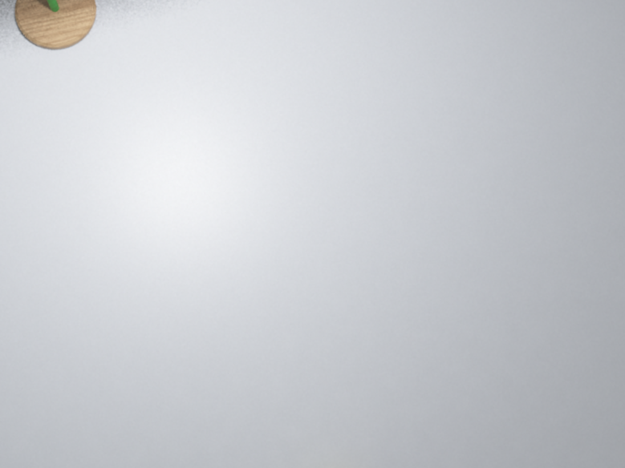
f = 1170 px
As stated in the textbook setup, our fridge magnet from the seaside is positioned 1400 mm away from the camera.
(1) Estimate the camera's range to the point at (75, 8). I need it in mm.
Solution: 893 mm.
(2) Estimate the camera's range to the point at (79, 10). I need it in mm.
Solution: 893 mm.
